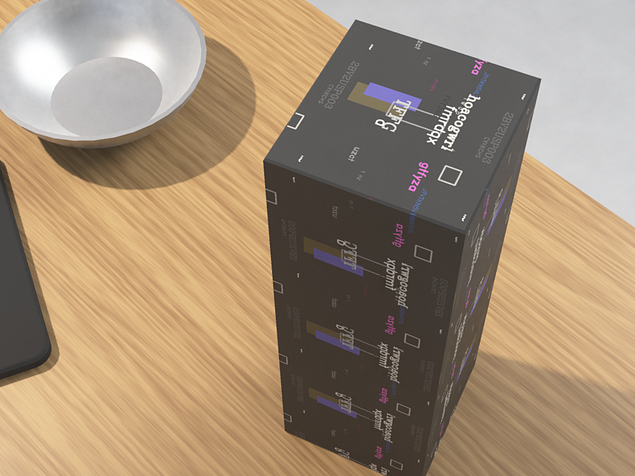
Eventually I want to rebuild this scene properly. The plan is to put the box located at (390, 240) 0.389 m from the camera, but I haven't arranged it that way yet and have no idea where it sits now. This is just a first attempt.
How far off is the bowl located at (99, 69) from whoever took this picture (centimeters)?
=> about 63.9 centimeters
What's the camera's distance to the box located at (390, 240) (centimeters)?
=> about 34.1 centimeters
